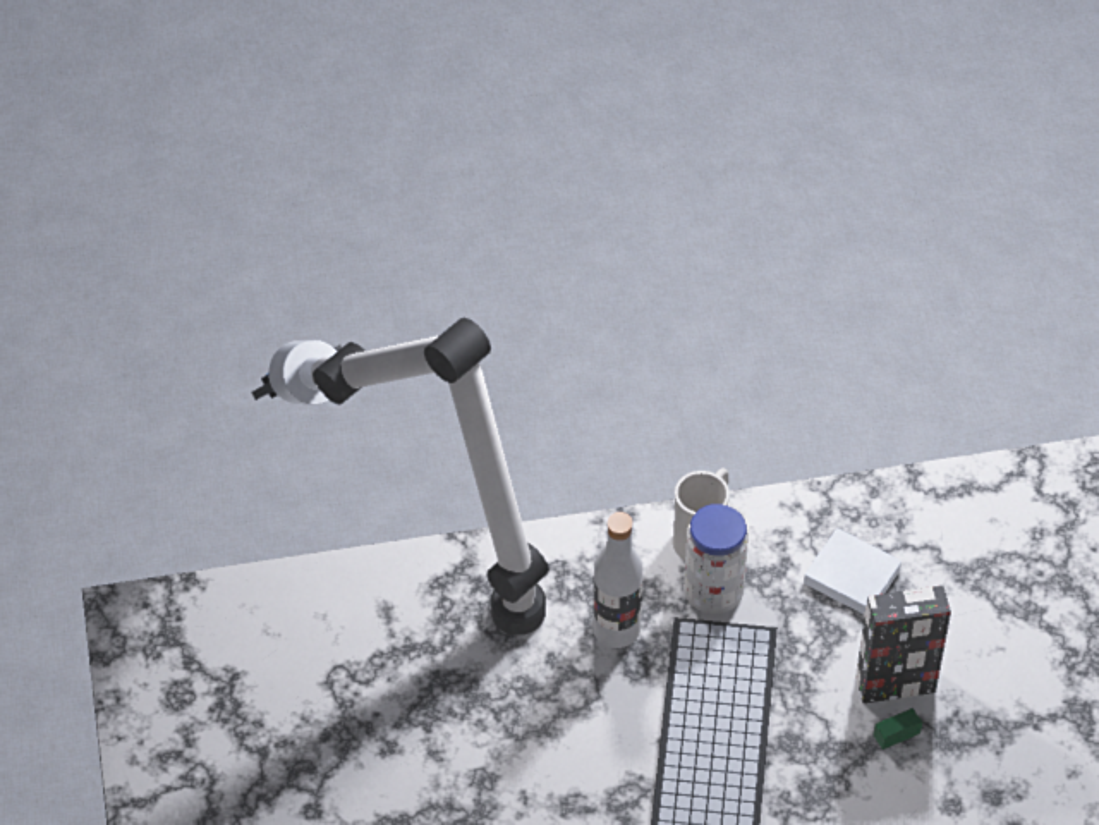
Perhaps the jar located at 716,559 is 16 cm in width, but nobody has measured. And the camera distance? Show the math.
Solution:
Physical span ≈ 7.4 cm
Edge pixels: (685, 556), (745, 561)
Apparent span = √((745 − 685)² + (561 − 556)²) = 60 px
Focal length ≈ 3040 px
Depth = focal length × physical span / apparent span = 3040 × 7.4 / 60 = 374.9 cm
